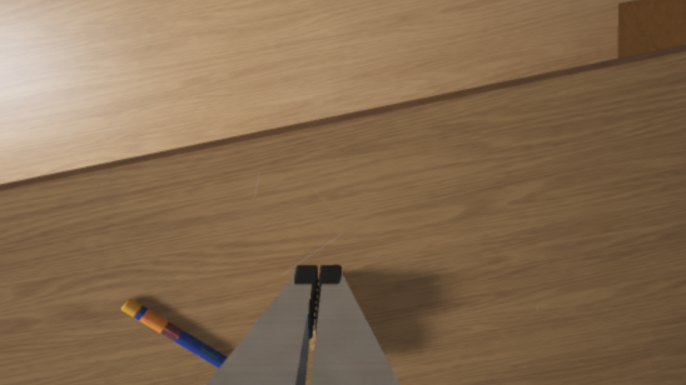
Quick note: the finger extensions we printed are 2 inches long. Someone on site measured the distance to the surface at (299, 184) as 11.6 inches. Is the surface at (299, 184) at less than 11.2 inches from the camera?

No

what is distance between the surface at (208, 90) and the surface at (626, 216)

34.2 inches

